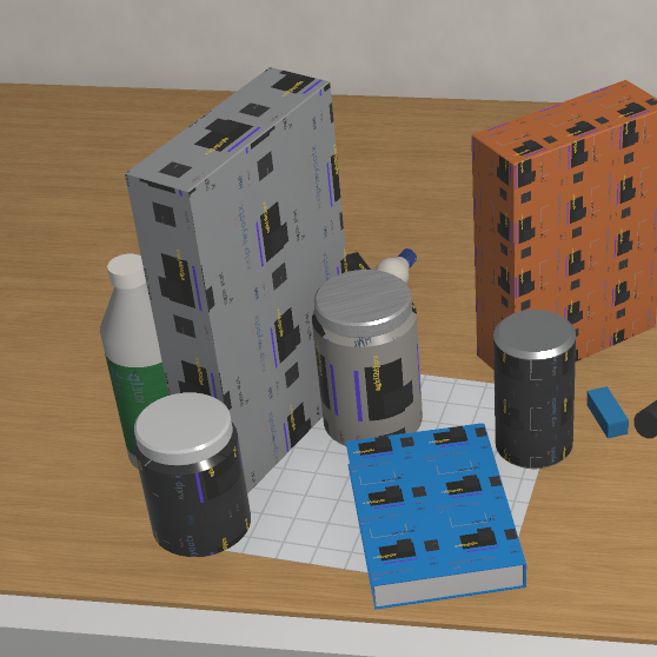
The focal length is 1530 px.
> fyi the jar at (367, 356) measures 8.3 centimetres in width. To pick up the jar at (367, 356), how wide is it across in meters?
0.083
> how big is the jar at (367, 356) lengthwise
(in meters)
0.139
